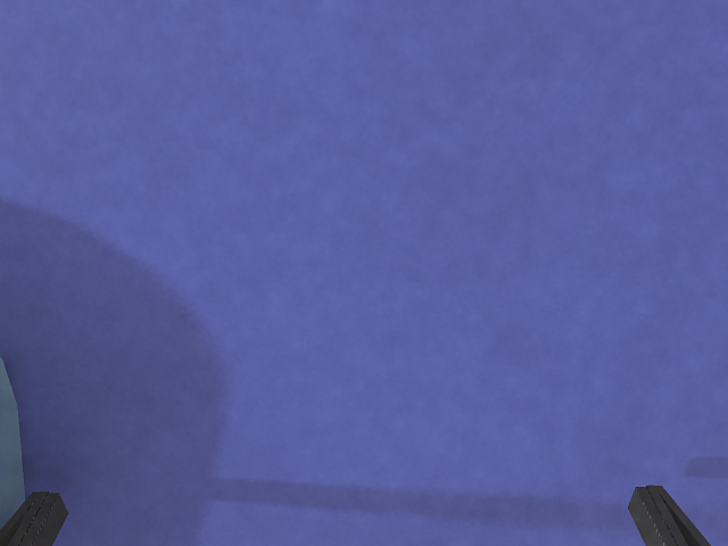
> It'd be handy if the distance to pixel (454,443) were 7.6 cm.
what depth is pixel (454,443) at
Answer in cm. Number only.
10.1
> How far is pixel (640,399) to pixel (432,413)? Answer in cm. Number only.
3.7
